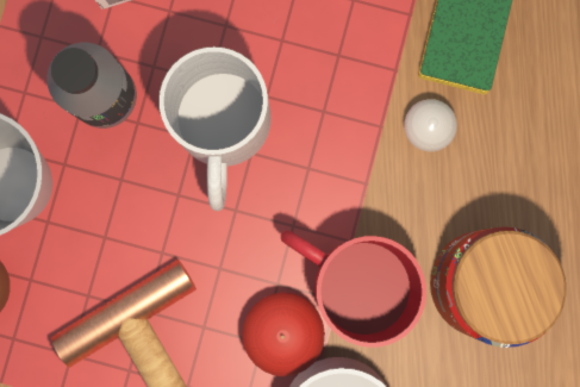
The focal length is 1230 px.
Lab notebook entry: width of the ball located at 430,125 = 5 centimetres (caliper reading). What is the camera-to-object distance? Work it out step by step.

Real size ≈ 5.0 cm (your figure)
Edge pixels: (405, 130), (455, 120)
Size in the image = sqrt((455 - 405)^2 + (130 - 120)^2) = 51 px
Depth = focal length * real size / size in the image = 1230 * 5.0 / 51 = 120.6 cm
